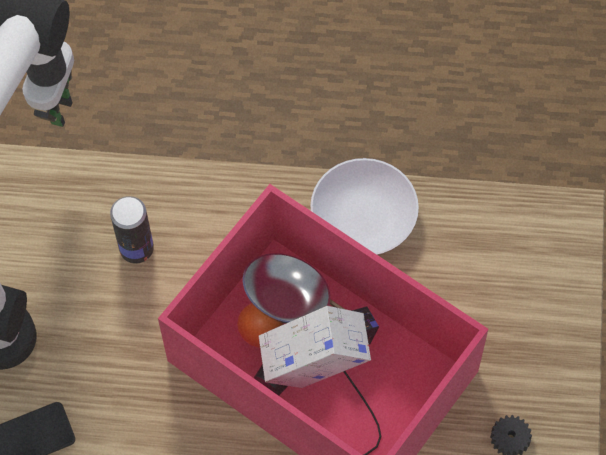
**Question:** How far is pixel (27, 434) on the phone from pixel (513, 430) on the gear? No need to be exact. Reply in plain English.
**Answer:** 0.7 meters

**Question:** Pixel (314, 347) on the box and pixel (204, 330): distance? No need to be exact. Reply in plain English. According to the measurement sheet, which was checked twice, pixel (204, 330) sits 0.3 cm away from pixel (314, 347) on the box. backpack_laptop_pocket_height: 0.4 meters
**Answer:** About 0.3 meters, going by the photo. Is 0.3 cm a typo?

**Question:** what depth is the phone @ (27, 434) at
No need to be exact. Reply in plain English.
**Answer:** Roughly 2.5 meters.

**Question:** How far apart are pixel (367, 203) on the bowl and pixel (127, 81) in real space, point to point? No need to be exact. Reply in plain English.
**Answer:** Roughly 1.2 meters.

